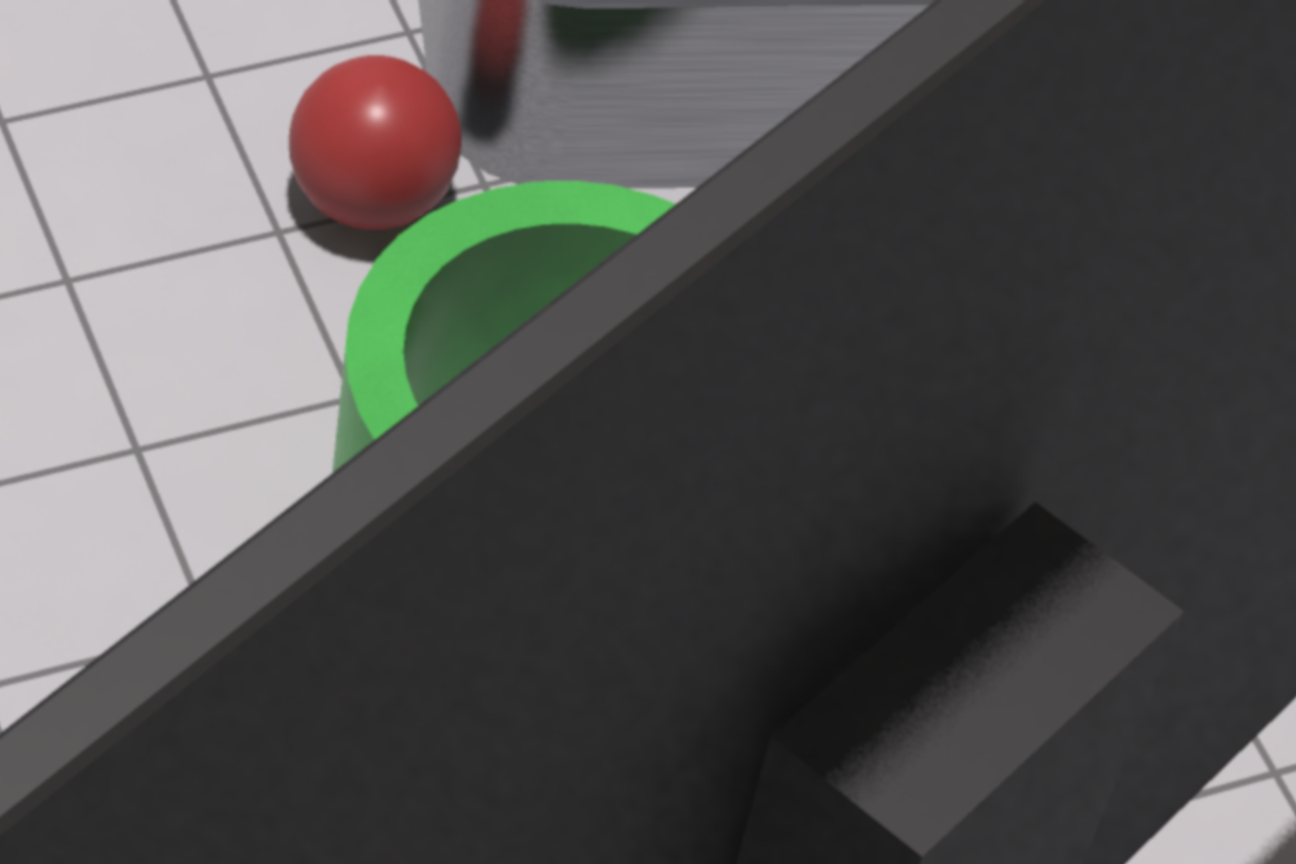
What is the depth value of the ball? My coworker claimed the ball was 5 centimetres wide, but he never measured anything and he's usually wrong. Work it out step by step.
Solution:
Physical size ≈ 3.9 cm
Opposite edges: (288, 142), (461, 142)
Apparent size = 461 − 288 = 173 px
Focal length ≈ 4010 px
Depth = focal length × physical size / apparent size = 4010 × 3.9 / 173 = 90.4 cm
